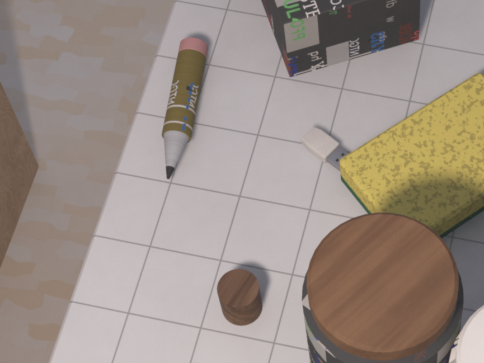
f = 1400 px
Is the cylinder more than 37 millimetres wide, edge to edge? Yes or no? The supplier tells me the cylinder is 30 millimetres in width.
no

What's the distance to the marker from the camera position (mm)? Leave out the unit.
1132

